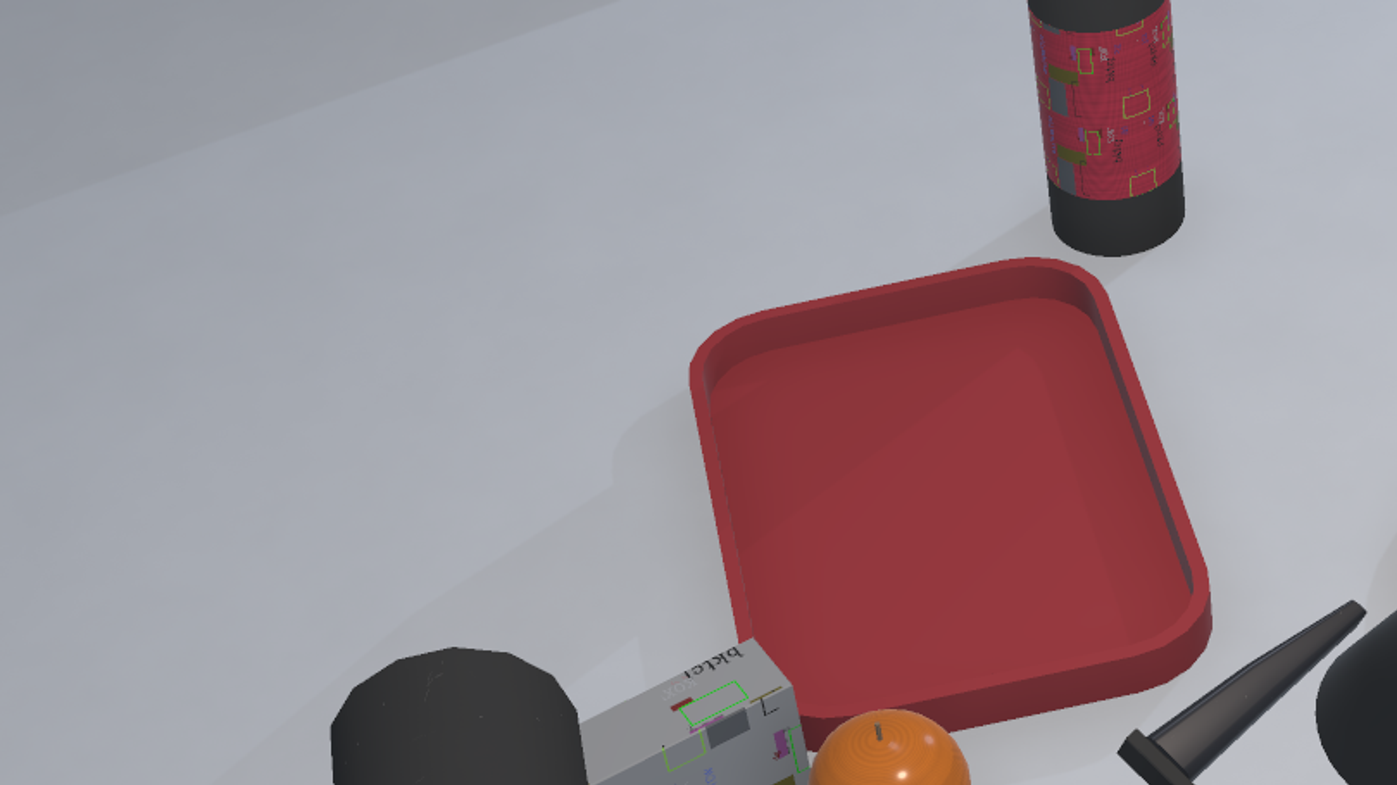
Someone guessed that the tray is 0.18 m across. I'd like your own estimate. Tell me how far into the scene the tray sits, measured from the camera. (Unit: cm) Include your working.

Physical span ~ 23.1 cm
Edge pixels: (721, 549), (1164, 456)
Span in pixels = sqrt((1164 - 721)**2 + (549 - 456)**2) = 453 px
Focal length ~ 3030 px
Depth = focal length * physical span / span in pixels = 3030 * 23.1 / 453 = 154.5 cm
